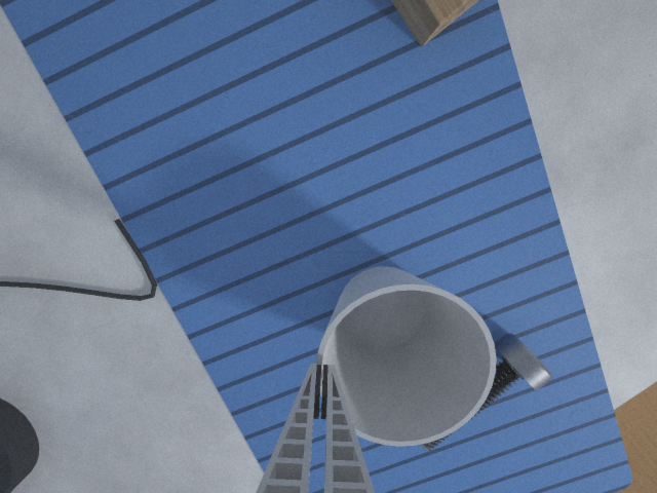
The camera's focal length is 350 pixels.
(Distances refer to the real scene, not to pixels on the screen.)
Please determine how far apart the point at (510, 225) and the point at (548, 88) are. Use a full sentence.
Measured in 3D, the distance from the point at (510, 225) to the point at (548, 88) is 4 inches.
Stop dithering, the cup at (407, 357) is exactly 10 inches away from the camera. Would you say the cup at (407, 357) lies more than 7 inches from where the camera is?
yes
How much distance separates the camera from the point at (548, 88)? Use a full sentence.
Relative to the camera, the point at (548, 88) sits at a depth of 9 inches.
